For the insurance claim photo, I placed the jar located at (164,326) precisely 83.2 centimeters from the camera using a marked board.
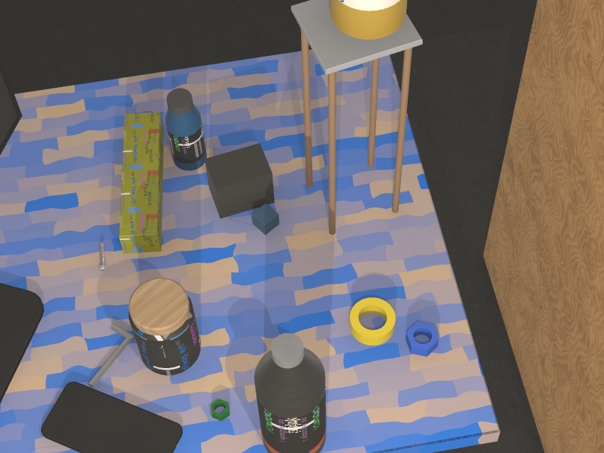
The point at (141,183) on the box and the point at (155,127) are 6.2 centimeters apart.
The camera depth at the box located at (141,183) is 96.6 centimeters.
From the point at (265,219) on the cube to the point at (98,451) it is 24 centimeters.
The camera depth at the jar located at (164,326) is 83.2 centimeters.
